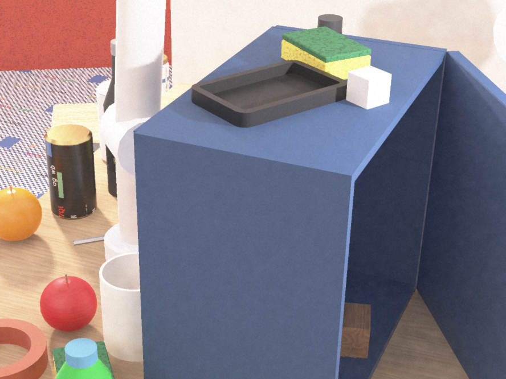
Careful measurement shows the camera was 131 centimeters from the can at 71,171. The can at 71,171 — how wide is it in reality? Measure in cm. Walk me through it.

Depth ≈ 131.0 cm (your figure)
Endpoints: (48, 173), (94, 170)
Apparent size = √((94 - 48)² + (173 - 170)²) = 46 px
Focal length ≈ 940 px
Actual size = depth · apparent size / focal length = 131.0 · 46 / 940 = 6.4 cm
